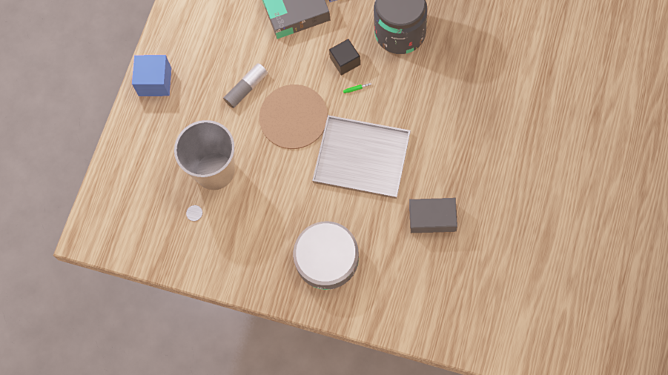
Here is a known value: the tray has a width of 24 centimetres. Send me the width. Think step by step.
Real size = 24.0 cm, as given
So the width is 24.0 cm.
